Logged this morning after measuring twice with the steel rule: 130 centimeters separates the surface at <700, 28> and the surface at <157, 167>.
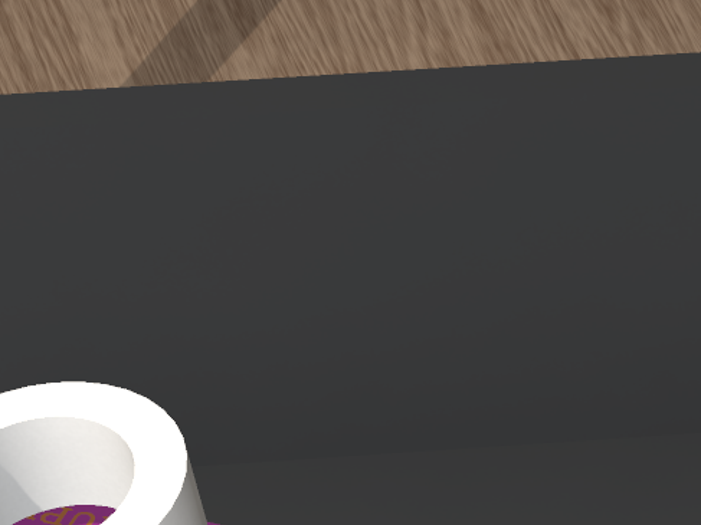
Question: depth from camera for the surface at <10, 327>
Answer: 87.6 centimeters.

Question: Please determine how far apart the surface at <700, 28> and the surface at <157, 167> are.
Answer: 130 centimeters.

